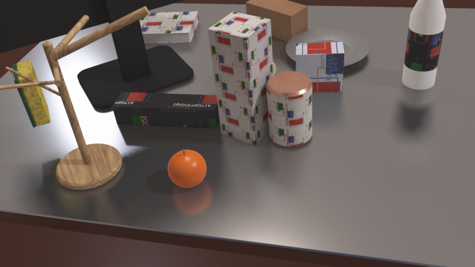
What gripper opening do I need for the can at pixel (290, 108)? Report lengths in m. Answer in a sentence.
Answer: My estimate is 0.072 meters.
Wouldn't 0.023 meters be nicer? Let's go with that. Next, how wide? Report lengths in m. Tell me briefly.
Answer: roughly 0.072 meters
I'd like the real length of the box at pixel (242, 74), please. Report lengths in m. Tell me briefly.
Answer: About 0.217 meters, I think.
